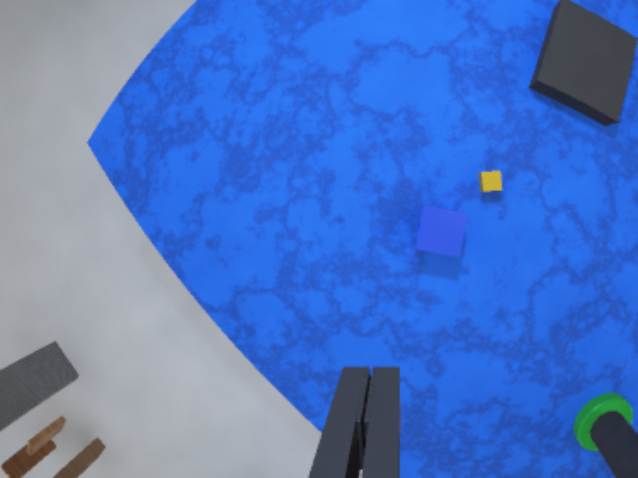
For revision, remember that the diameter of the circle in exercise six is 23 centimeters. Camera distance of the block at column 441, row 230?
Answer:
33.9 centimeters
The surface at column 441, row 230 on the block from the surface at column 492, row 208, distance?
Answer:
7.7 centimeters
